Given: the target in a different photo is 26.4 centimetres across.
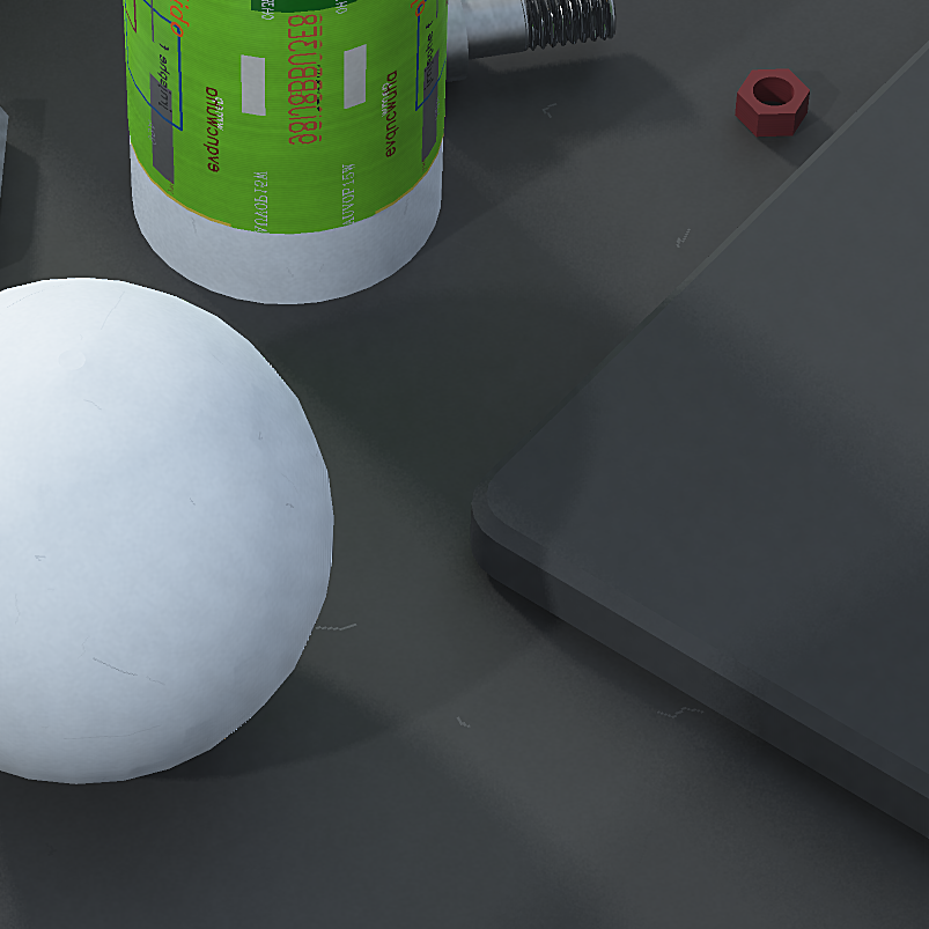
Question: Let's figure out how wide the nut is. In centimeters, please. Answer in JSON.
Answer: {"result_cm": 1.1}

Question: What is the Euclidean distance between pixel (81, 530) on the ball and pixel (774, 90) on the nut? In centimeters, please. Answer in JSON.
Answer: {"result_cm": 17.8}

